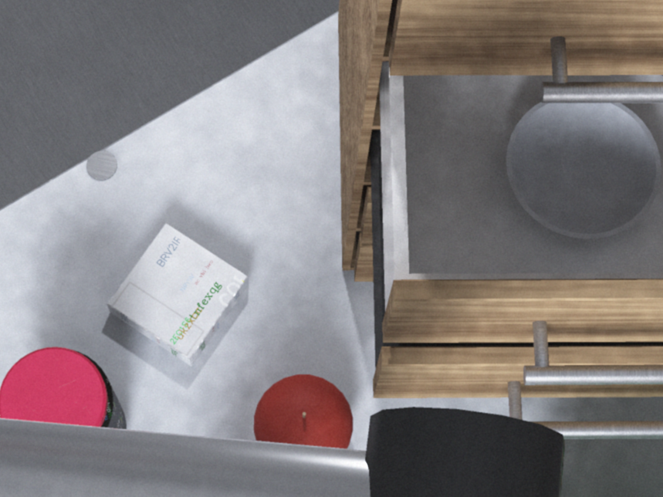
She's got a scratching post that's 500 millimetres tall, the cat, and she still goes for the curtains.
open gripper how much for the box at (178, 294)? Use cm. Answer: approximately 8.3cm
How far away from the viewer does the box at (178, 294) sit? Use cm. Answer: approximately 129.2cm
